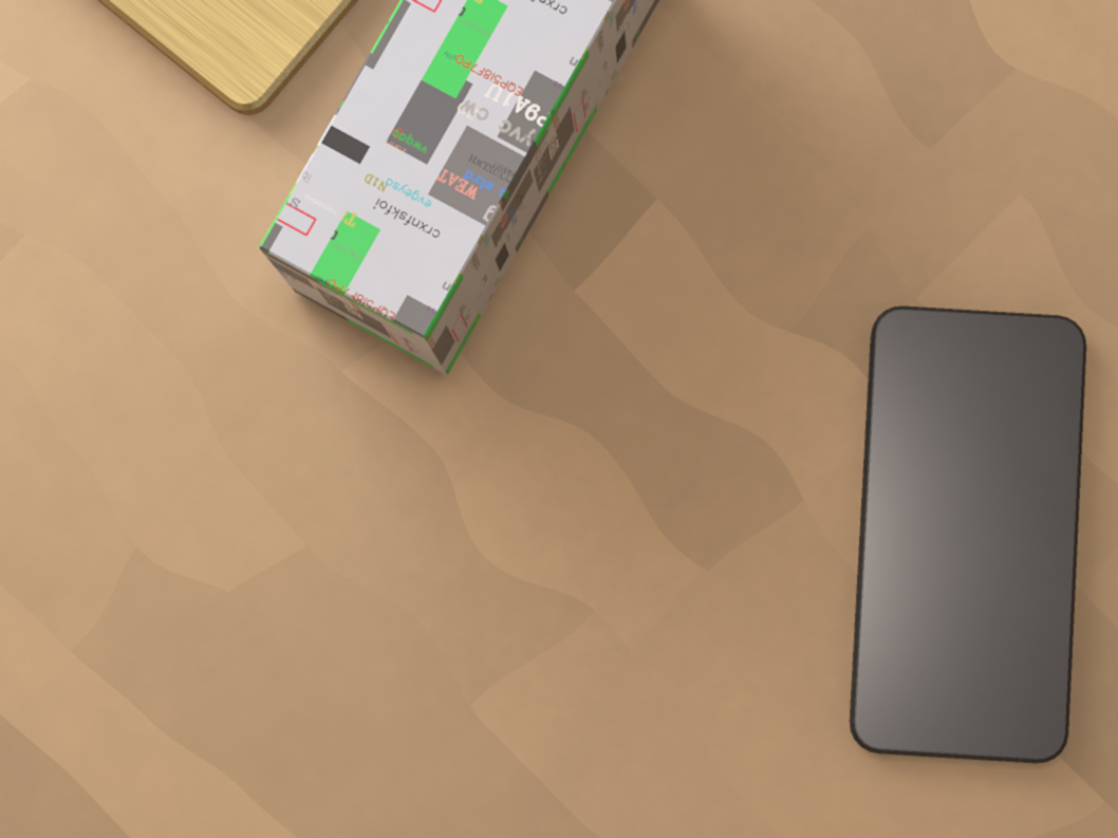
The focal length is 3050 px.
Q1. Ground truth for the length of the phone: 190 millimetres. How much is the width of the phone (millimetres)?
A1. 92 millimetres

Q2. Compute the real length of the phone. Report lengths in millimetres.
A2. 190 millimetres.

